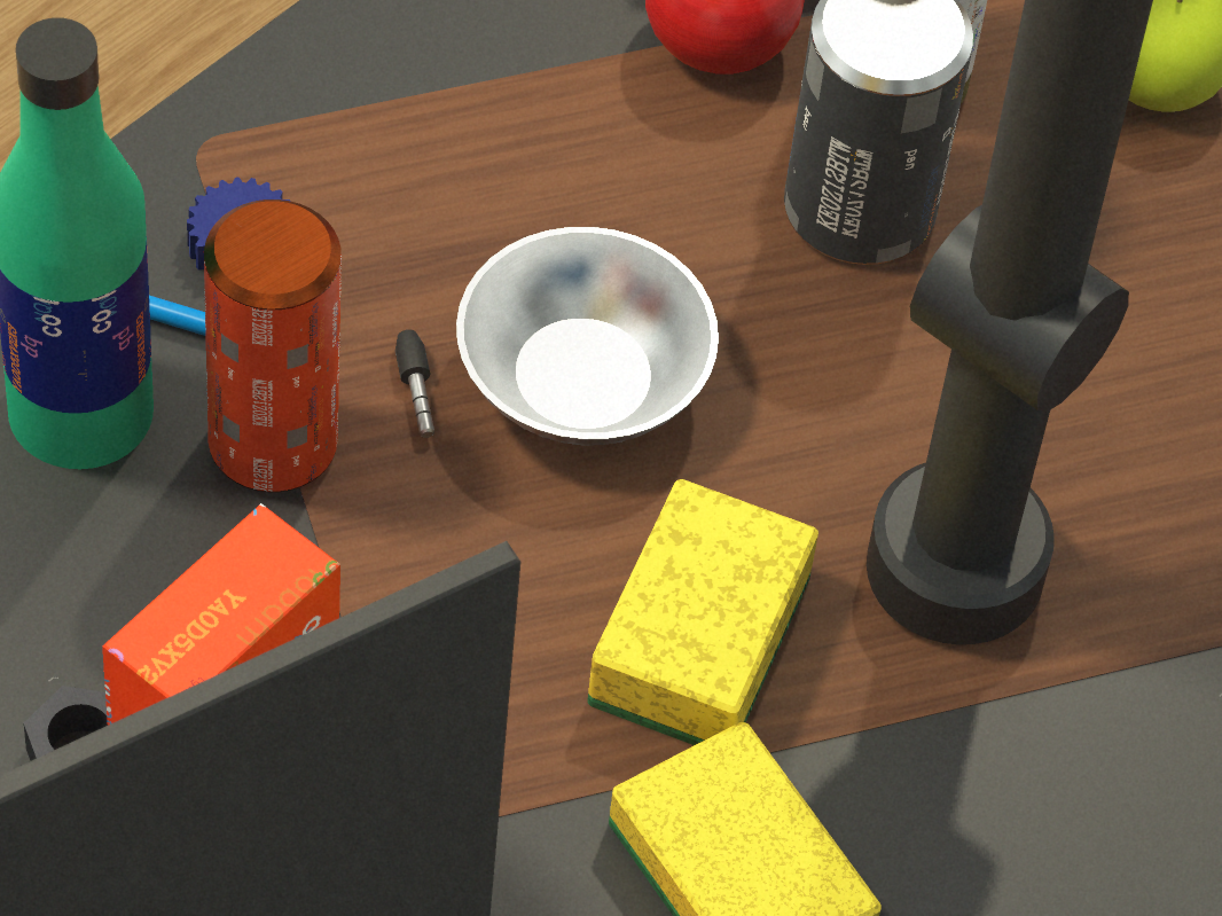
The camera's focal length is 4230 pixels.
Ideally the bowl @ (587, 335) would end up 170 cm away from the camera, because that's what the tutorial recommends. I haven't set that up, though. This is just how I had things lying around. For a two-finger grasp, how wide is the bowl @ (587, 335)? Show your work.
Depth ~ 173.9 cm
Endpoints: (457, 335), (718, 335)
Apparent size = 718 - 457 = 261 px
Physical size = depth * apparent size / focal length = 173.9 * 261 / 4230 = 10.7 cm
